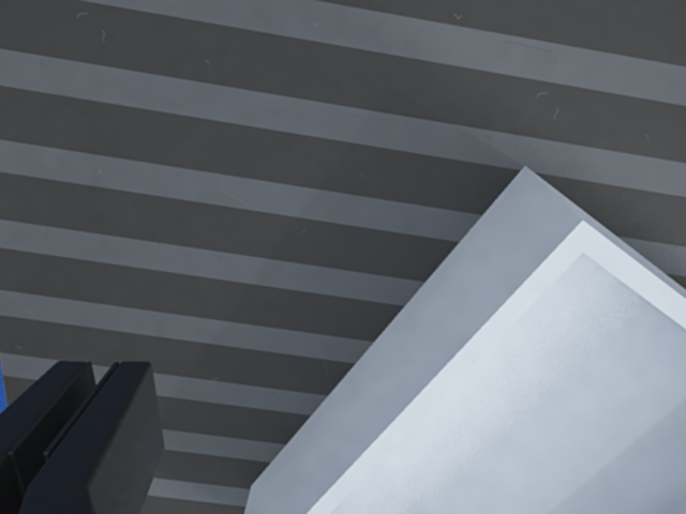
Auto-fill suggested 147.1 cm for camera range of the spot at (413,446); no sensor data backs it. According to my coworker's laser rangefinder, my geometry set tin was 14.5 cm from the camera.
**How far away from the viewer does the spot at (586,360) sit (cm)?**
24 centimetres

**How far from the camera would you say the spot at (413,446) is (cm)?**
26.5 centimetres

